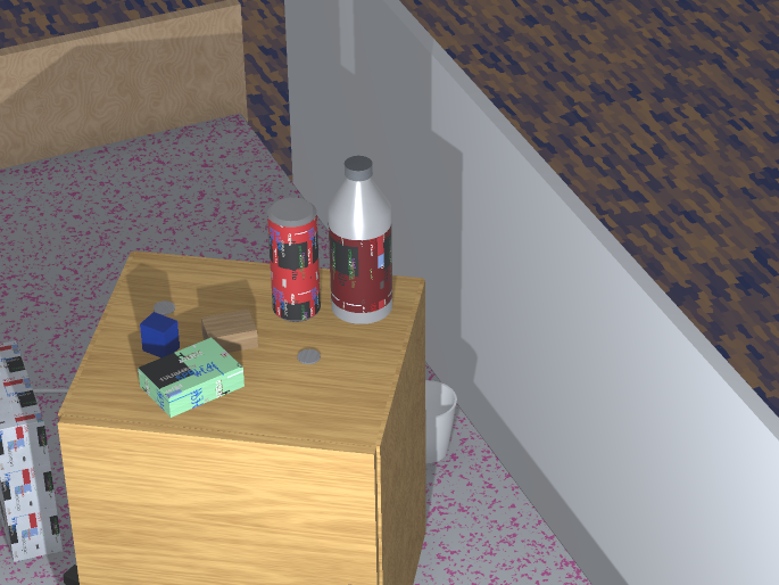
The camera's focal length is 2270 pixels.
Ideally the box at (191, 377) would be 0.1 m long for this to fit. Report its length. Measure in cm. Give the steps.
Distance from the camera ≈ 238.4 cm
Edges: (148, 394), (234, 359)
Span in pixels = sqrt((234 - 148)^2 + (394 - 359)^2) = 93 px
Actual span = distance from the camera * span in pixels / focal length = 238.4 * 93 / 2270 = 9.8 cm
